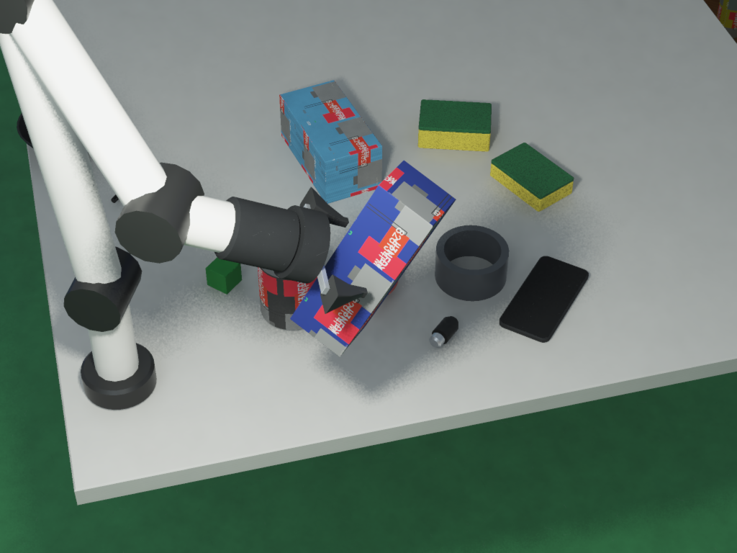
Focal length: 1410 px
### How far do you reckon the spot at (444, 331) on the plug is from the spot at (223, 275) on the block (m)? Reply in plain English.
About 0.3 m.

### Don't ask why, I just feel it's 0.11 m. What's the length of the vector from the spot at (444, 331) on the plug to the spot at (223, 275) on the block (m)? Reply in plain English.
It comes to 0.3 m.

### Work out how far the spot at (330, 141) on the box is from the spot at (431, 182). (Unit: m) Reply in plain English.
roughly 0.51 m

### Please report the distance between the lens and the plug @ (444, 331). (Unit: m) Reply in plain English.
1.79 m or so.

